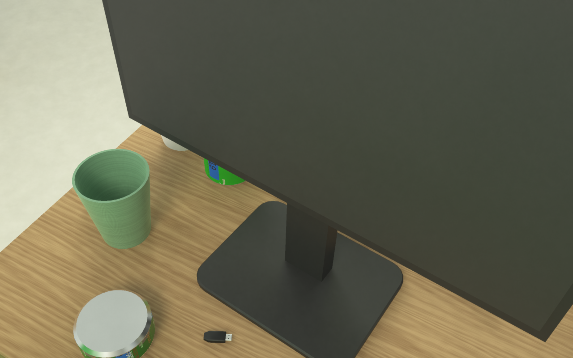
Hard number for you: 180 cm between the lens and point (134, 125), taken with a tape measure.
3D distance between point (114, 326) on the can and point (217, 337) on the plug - 9.2 cm
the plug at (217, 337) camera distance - 52.7 cm
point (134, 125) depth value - 180 cm
